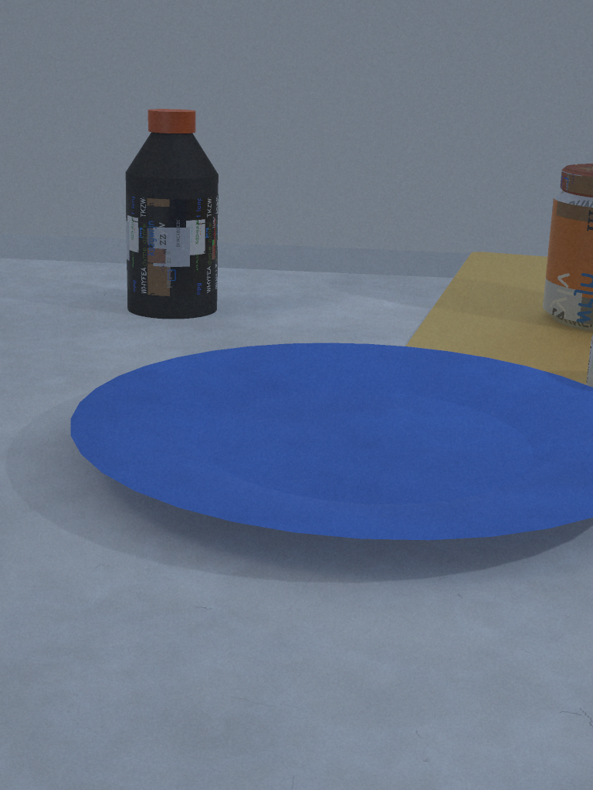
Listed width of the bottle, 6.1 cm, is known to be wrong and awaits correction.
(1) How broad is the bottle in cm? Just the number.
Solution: 5.8
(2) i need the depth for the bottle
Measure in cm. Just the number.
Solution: 69.8
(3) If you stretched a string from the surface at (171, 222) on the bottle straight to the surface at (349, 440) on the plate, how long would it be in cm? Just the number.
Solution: 26.2
